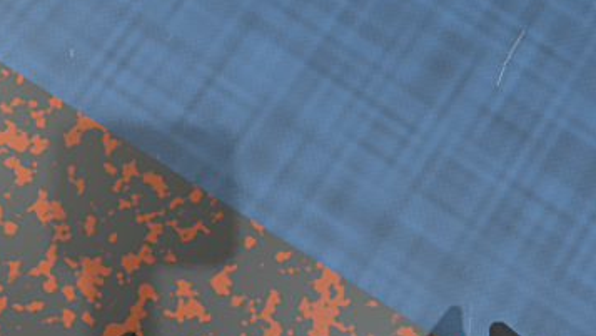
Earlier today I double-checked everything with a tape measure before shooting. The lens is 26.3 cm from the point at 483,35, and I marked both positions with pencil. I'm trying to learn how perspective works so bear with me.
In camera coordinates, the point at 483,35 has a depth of 26.3 cm.
